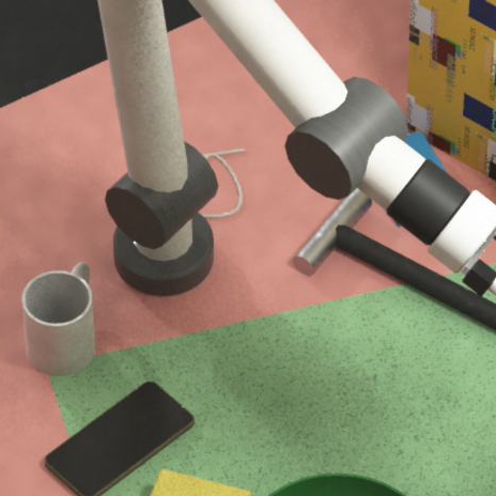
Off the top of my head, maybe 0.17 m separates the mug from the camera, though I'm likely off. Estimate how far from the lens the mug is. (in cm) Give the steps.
Actual span ≈ 10.7 cm
Edges: (54, 270), (63, 375)
Apparent span = √((63 − 54)² + (375 − 270)²) = 105 px
Focal length ≈ 4140 px
Distance = focal length × actual span / apparent span = 4140 × 10.7 / 105 = 421.9 cm
